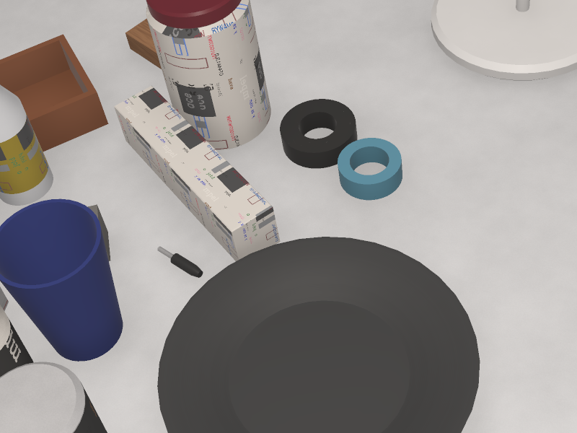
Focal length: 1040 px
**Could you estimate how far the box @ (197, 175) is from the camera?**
82.2 cm

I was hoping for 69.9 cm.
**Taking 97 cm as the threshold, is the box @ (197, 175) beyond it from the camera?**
nope

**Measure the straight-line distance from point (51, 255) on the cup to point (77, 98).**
19.4 cm

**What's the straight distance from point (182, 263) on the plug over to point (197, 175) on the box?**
7.1 cm

